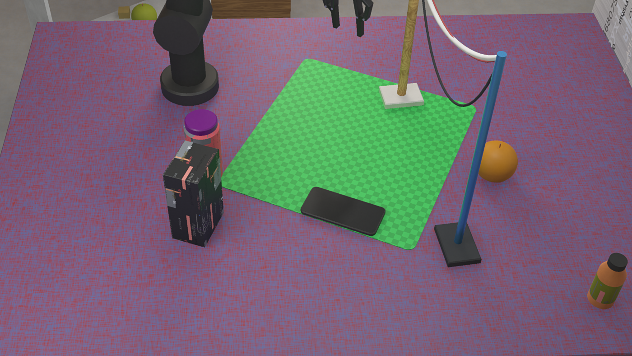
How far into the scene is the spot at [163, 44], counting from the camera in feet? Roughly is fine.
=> 6 ft
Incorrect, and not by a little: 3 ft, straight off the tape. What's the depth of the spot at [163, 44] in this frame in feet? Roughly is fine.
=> 3 ft
